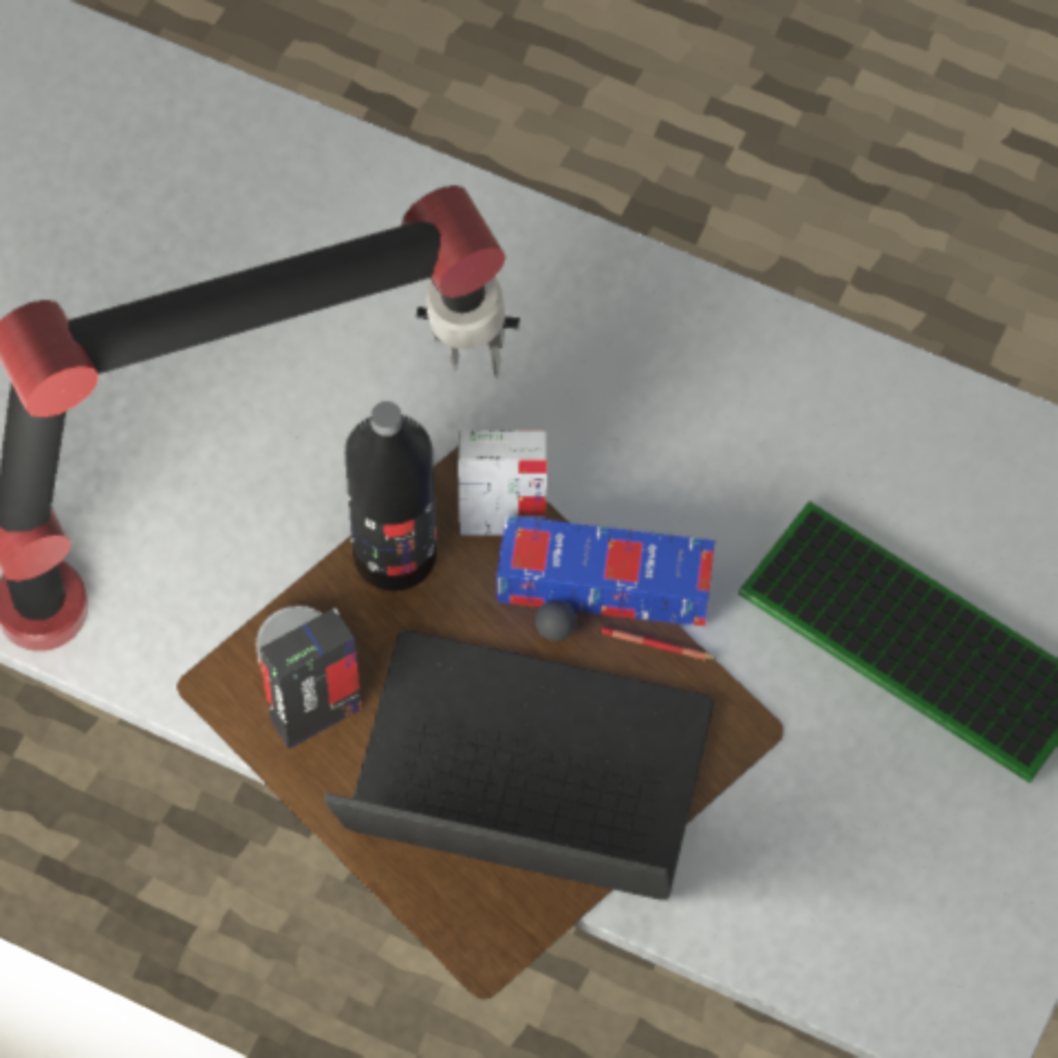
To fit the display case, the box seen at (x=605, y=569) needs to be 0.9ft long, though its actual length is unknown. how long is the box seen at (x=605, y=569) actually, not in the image 0.7ft
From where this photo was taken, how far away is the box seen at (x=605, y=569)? 12.5ft
